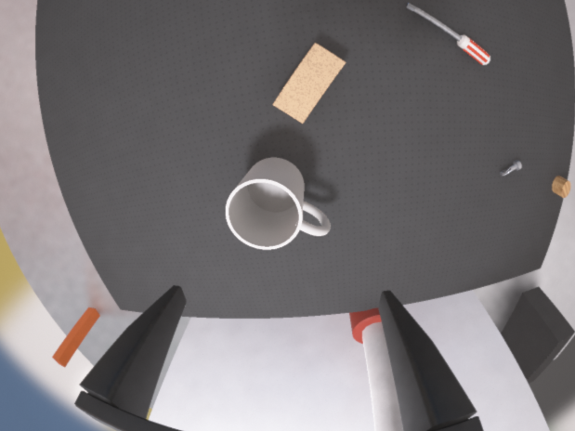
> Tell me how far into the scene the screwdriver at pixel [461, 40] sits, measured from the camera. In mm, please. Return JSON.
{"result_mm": 191}
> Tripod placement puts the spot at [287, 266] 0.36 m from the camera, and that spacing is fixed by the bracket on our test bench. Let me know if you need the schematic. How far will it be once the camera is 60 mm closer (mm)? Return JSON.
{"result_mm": 300}
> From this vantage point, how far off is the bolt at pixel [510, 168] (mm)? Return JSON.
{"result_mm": 251}
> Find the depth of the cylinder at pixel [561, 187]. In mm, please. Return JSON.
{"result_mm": 233}
